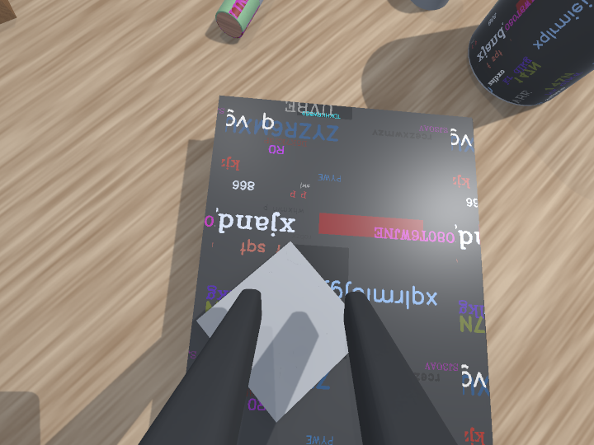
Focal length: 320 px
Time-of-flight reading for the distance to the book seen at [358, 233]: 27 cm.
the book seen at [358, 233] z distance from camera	27 cm
